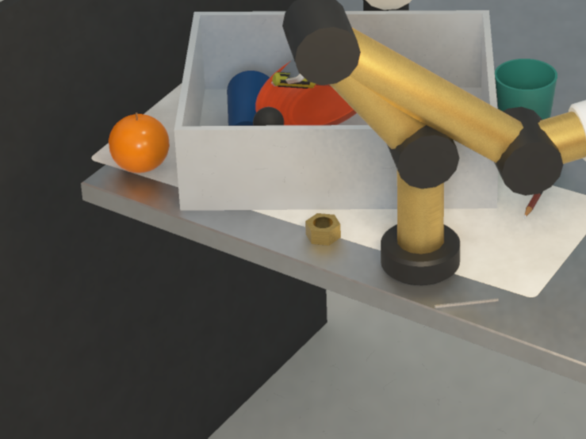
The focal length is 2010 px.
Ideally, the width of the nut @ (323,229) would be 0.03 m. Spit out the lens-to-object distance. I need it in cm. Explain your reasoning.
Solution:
Actual size ≈ 4.3 cm
Opposite edges: (305, 229), (340, 229)
Apparent size = 340 - 305 = 35 px
Distance from the camera = focal length * actual size / apparent size = 2010 * 4.3 / 35 = 246.9 cm
